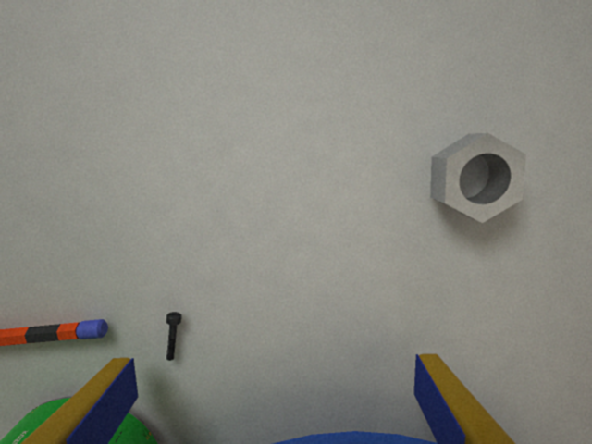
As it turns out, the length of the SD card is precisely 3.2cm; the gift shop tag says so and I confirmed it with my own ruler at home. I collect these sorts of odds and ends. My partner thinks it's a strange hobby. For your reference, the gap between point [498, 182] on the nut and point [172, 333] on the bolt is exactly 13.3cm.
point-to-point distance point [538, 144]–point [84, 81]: 16.2cm
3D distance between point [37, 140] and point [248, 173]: 7.6cm
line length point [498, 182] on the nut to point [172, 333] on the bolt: 13.3cm
